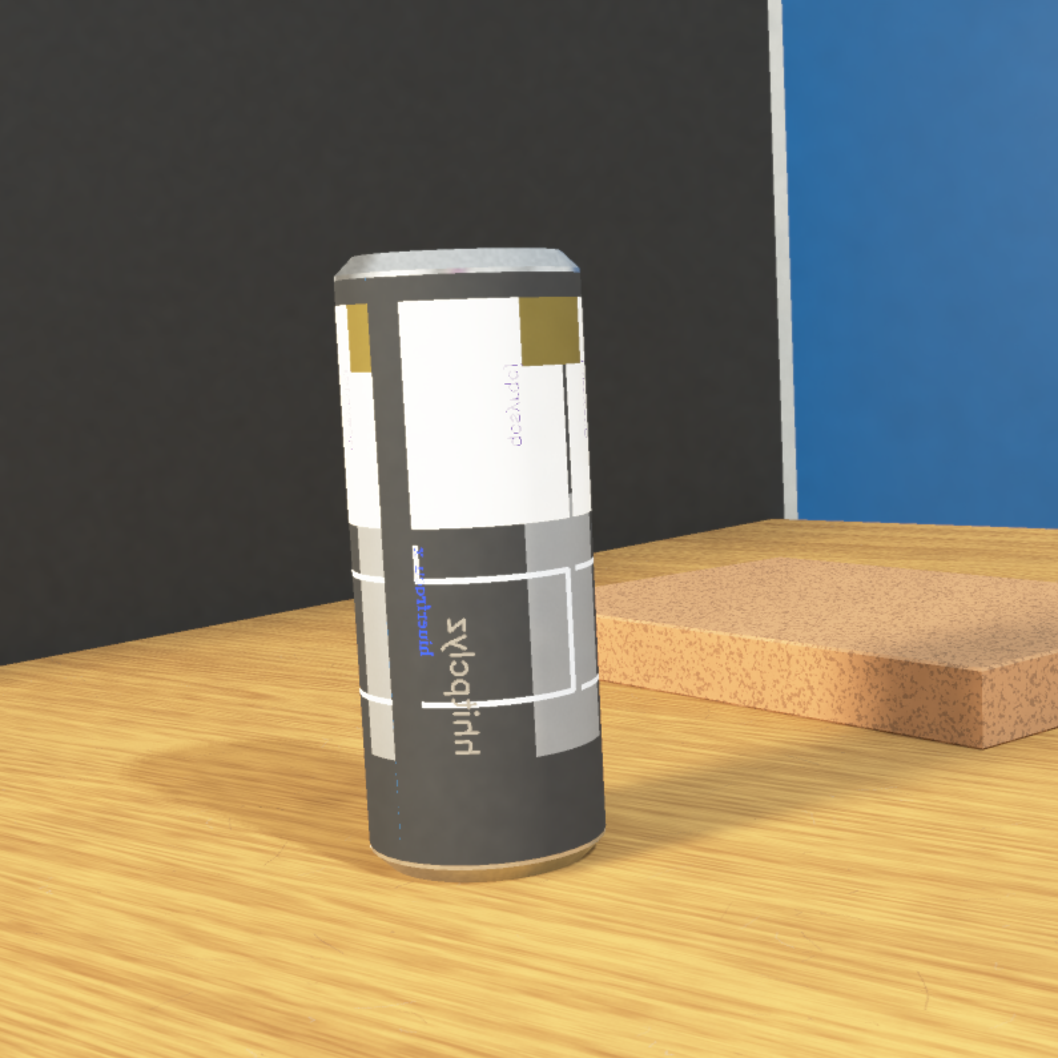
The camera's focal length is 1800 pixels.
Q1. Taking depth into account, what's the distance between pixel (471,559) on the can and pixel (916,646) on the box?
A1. 0.186 metres.

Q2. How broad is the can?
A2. 0.051 metres.

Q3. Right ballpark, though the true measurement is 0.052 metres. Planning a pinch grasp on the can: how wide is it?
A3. 0.052 metres.

